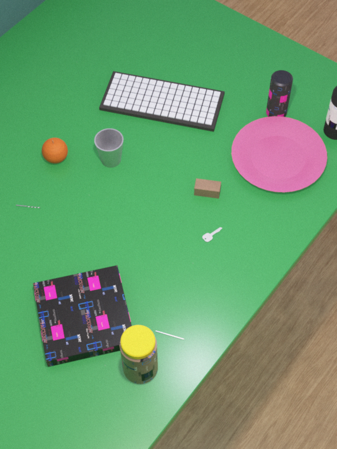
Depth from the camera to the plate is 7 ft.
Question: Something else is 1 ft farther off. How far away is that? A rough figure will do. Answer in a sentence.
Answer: It works out to 8 ft.

